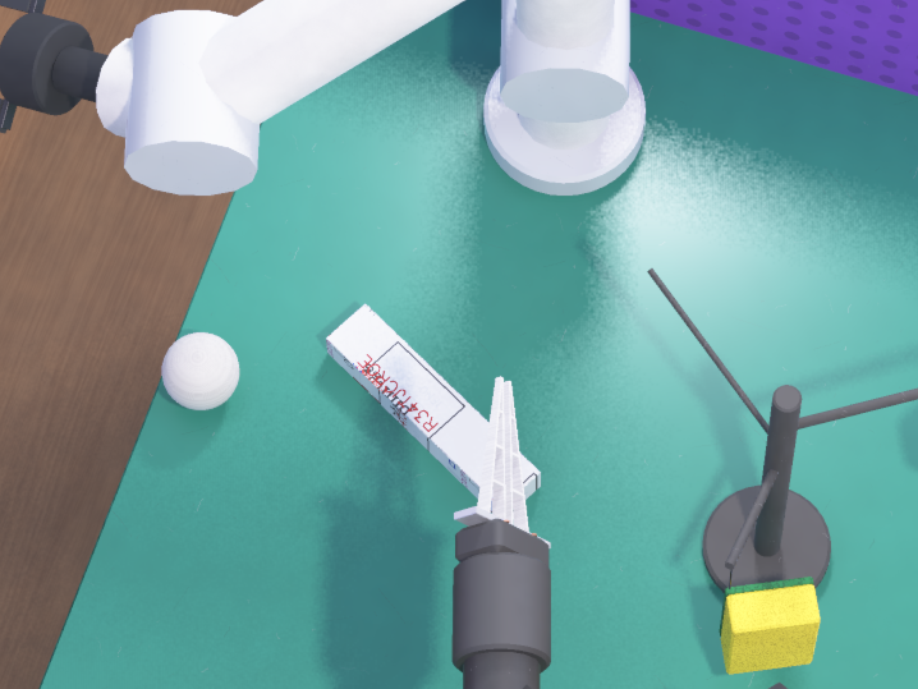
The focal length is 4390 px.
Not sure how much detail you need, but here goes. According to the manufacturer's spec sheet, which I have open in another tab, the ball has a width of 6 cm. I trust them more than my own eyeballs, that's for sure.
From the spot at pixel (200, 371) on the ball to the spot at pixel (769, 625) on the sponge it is 52 cm.
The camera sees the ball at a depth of 349 cm.
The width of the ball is 6 cm.
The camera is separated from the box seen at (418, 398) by 351 cm.
